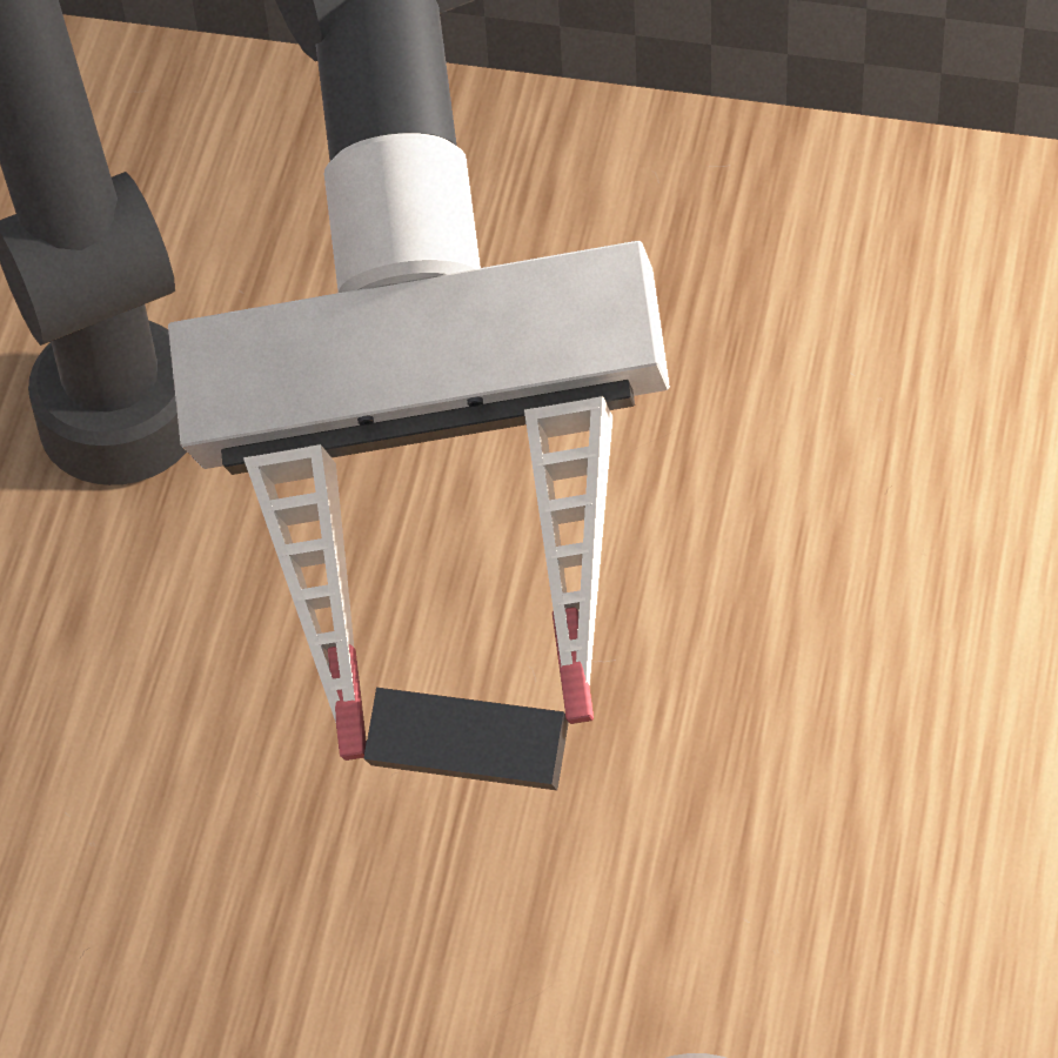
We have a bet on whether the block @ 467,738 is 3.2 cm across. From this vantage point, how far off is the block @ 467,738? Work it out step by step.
Physical size ≈ 2.3 cm
Opposite edges: (461, 777), (471, 699)
Size in the image = √((471 − 461)² + (777 − 699)²) = 79 px
Focal length ≈ 3450 px
Depth = focal length × physical size ÷ size in the image = 3450 × 2.3 ÷ 79 = 100.4 cm
